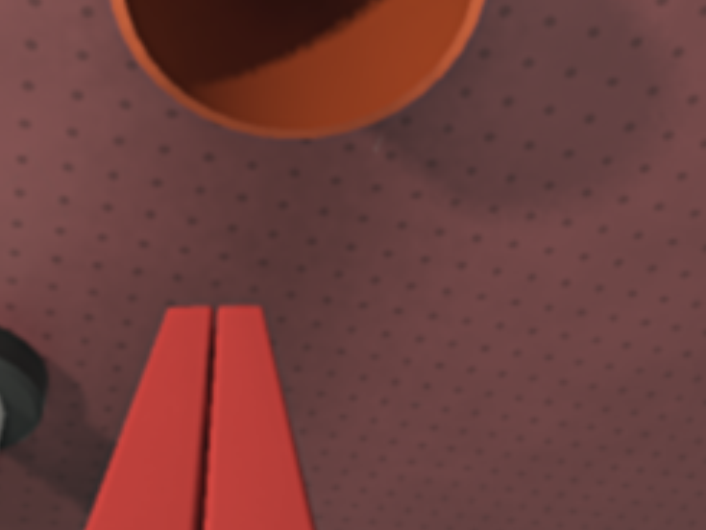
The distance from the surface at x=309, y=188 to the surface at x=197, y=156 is 48 mm.
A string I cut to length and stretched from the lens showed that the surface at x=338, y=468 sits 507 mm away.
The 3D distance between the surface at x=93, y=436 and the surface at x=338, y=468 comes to 141 mm.
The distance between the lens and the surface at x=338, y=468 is 507 mm.
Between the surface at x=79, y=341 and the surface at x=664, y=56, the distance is 285 mm.
